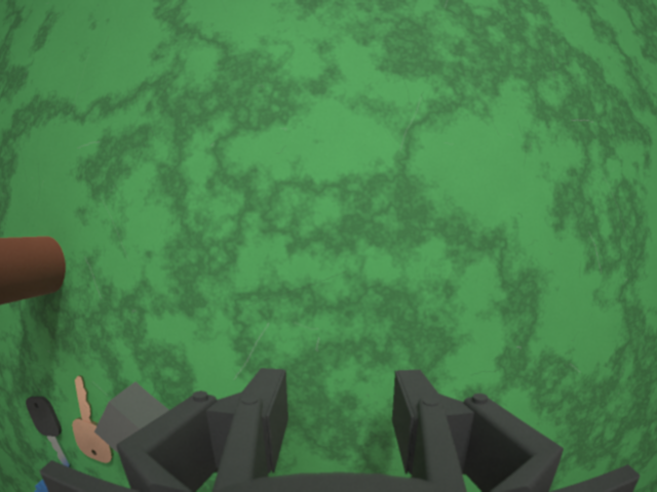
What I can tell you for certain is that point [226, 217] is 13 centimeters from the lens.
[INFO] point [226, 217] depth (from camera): 13 centimeters
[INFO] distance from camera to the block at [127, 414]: 11.4 centimeters
